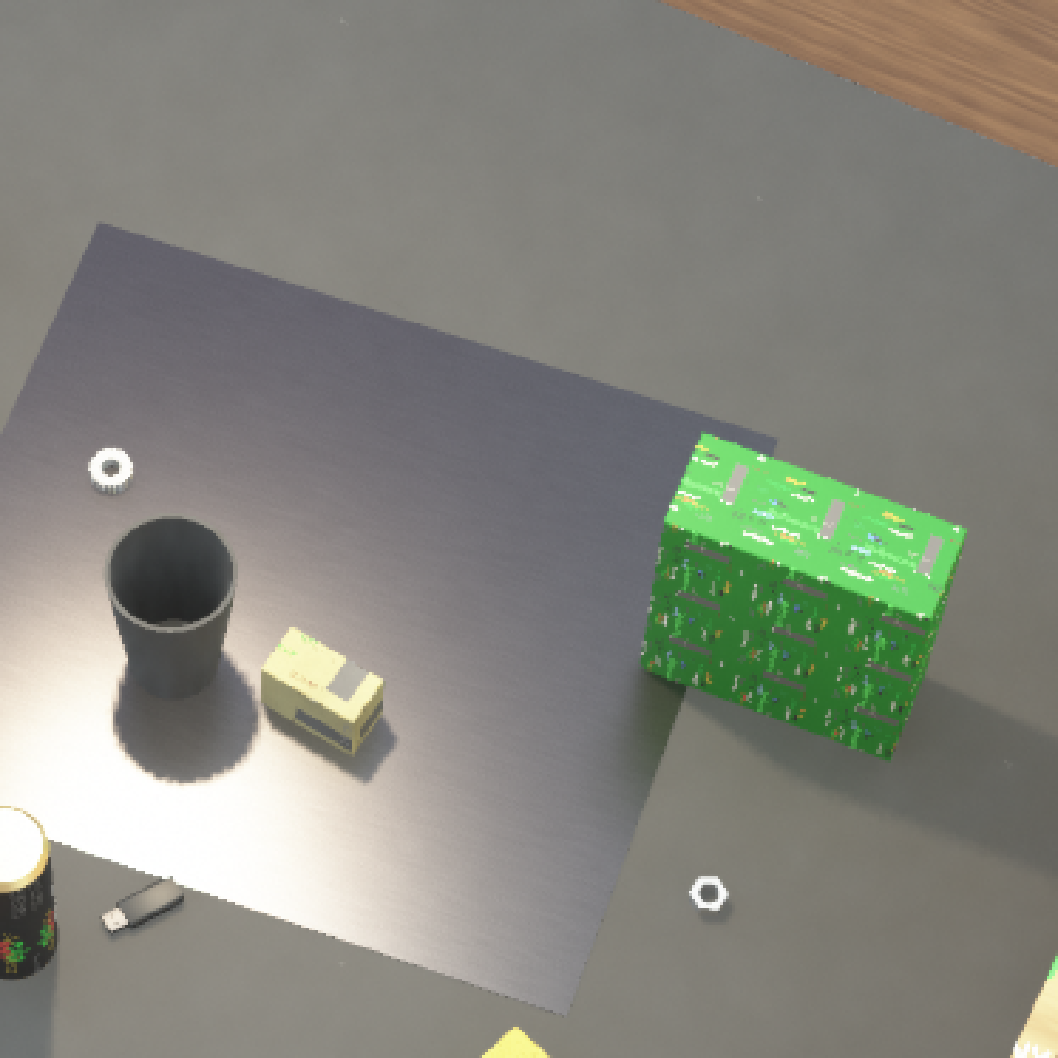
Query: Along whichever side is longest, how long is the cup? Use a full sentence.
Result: Along its longest axis, the cup measures 0.11 metres.
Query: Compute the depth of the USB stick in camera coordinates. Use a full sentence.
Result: The depth of the USB stick is 2.61 metres.
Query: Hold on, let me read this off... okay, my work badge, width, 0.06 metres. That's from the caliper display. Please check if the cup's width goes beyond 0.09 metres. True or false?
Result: false
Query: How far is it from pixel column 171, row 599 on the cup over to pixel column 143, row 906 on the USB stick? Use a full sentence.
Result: The Euclidean distance from pixel column 171, row 599 on the cup to pixel column 143, row 906 on the USB stick measures 0.19 metres.
